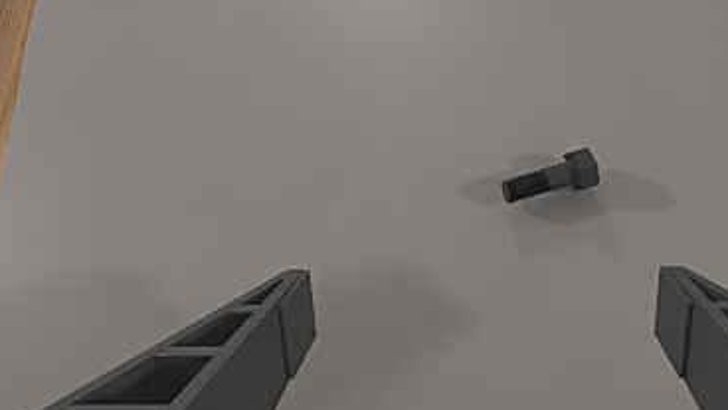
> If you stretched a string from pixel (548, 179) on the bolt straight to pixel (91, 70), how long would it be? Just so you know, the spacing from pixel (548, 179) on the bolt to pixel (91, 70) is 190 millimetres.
It's 190 millimetres, as stated.
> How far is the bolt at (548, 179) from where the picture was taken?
That's 162 millimetres.
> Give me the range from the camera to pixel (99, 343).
That's 177 millimetres.
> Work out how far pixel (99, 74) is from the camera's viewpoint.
That's 239 millimetres.
